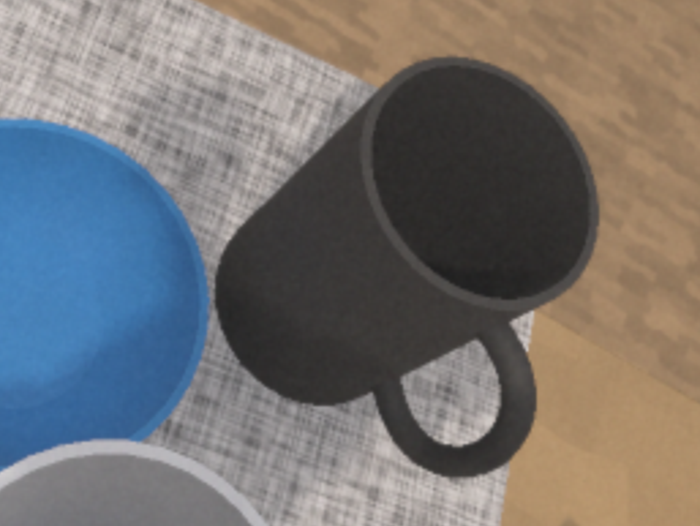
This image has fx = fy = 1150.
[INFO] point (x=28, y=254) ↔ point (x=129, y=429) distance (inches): 2.8
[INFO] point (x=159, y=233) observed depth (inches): 14.4
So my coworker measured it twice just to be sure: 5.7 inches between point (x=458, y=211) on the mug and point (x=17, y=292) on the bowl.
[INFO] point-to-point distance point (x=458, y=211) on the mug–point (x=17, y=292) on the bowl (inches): 5.7
